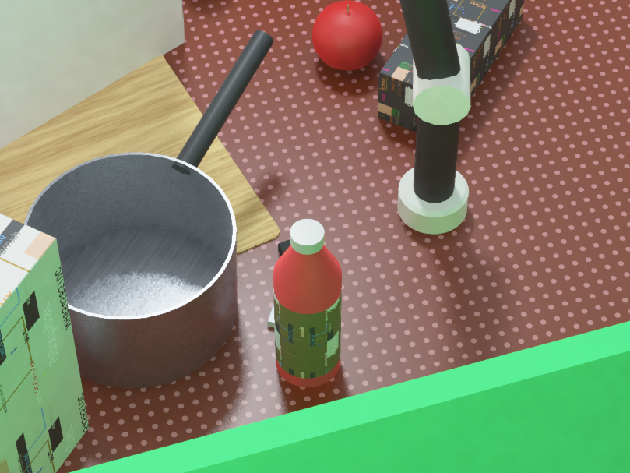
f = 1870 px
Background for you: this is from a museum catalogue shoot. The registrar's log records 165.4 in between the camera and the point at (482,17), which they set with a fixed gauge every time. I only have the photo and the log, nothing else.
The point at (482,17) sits 165.4 in from the camera.
